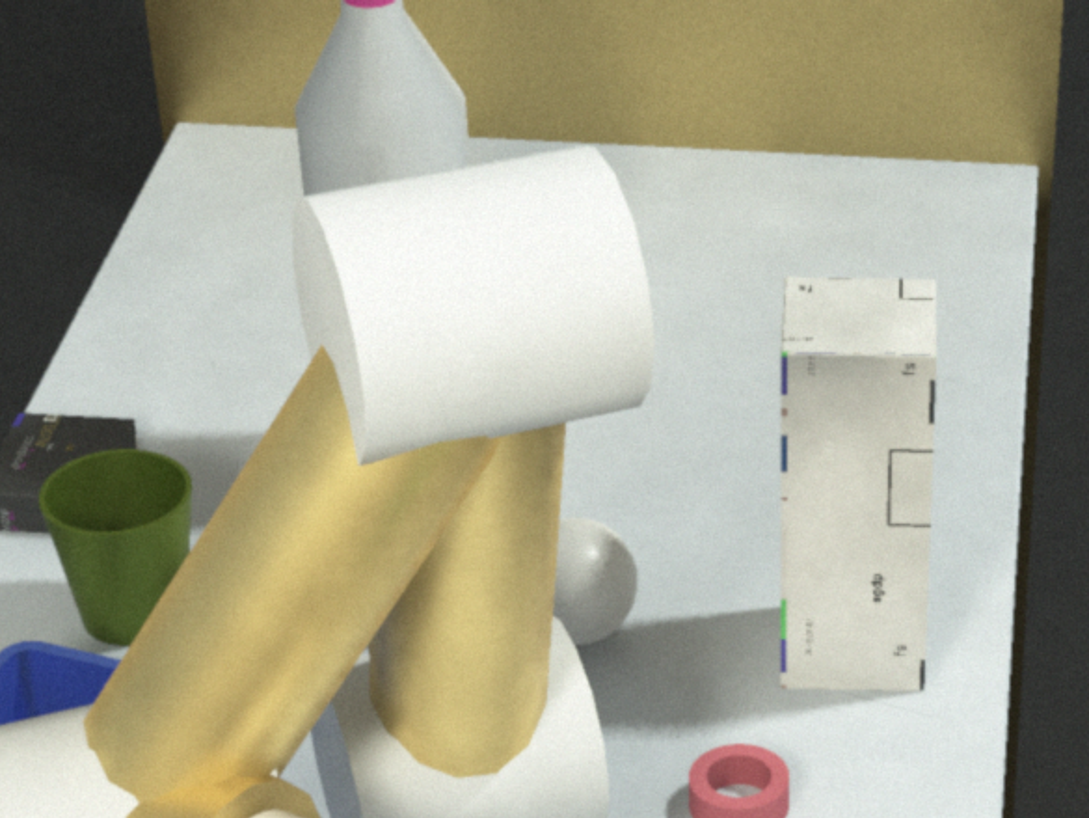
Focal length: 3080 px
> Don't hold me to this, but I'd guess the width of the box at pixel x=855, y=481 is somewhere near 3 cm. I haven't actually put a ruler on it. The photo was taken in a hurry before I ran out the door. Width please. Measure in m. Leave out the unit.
0.07
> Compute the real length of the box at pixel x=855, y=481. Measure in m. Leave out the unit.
0.22
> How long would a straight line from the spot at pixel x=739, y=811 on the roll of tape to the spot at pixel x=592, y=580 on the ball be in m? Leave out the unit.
0.16
